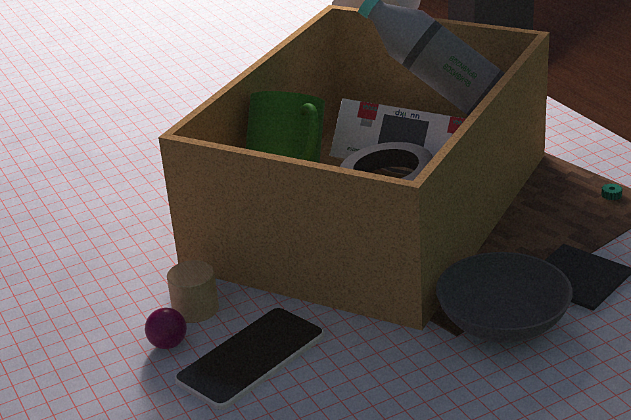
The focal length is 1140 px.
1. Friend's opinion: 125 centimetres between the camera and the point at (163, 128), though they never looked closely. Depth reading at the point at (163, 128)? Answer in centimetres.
roughly 161.5 centimetres
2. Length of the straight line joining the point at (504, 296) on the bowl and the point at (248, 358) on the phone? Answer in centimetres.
roughly 27.9 centimetres
